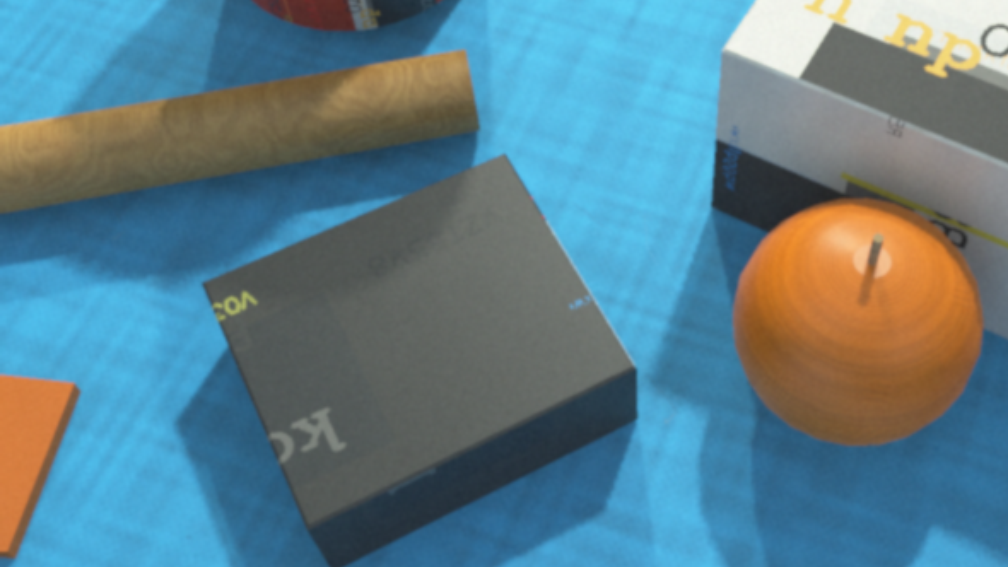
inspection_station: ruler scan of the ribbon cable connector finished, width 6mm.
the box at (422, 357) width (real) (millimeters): 86
